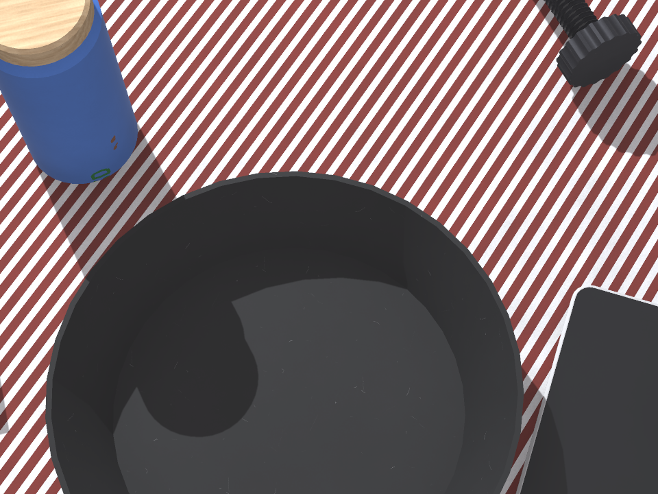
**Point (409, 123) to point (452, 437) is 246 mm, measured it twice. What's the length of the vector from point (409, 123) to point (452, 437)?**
246 mm

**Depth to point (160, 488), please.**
977 mm

